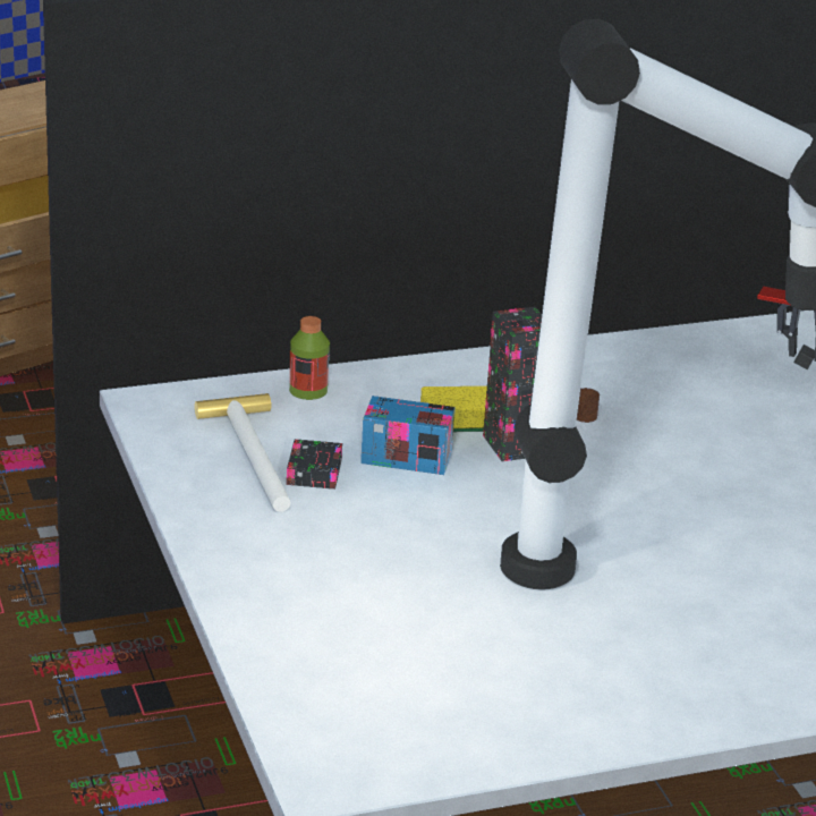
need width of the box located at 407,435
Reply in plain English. The box located at 407,435 measures 13 centimetres across.
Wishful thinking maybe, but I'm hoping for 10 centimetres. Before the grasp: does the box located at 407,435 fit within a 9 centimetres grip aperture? no
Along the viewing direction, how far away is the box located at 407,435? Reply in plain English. Measured from the camera, the box located at 407,435 is 314 centimetres away.
